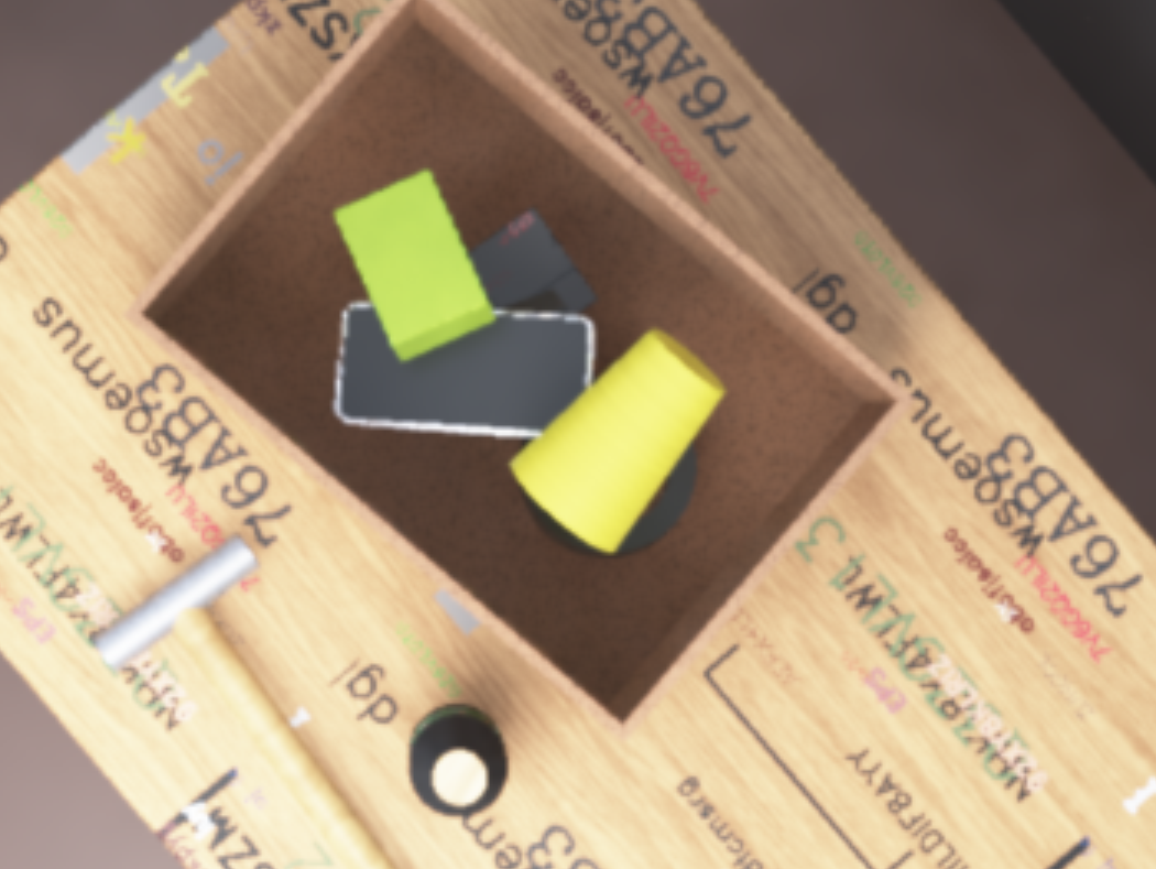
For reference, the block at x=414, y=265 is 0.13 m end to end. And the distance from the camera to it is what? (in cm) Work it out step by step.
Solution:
Real span ~ 13.0 cm (given)
Edges: (382, 193), (447, 338)
Span in the image = sqrt((447 - 382)**2 + (338 - 193)**2) = 159 px
Focal length ~ 5150 px
Depth = focal length * real span / span in the image = 5150 * 13.0 / 159 = 421.1 cm
